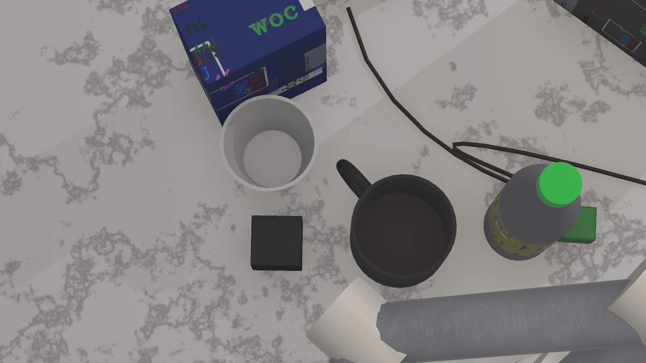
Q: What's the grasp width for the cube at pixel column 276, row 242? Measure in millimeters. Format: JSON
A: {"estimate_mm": 42}
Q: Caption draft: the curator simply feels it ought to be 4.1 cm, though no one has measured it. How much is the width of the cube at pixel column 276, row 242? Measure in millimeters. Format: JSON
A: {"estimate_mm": 42}
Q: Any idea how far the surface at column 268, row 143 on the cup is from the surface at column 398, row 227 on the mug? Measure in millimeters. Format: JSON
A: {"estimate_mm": 133}
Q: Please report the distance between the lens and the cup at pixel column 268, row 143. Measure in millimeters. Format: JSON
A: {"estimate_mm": 1240}
